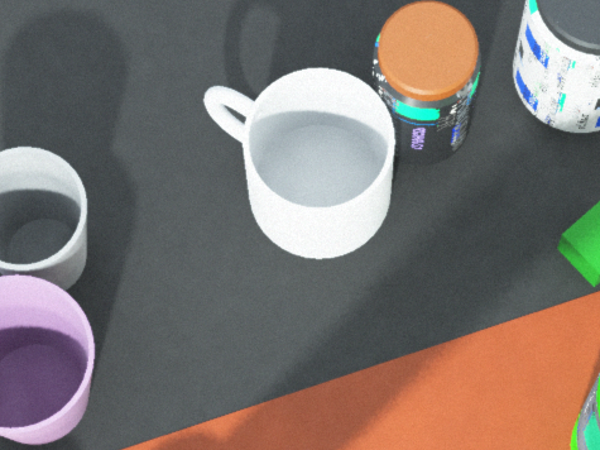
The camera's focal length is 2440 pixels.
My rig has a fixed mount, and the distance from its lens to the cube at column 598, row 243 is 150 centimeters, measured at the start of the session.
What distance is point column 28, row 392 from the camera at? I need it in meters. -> ~1.51 m.
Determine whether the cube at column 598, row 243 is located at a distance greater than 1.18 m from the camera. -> Yes.
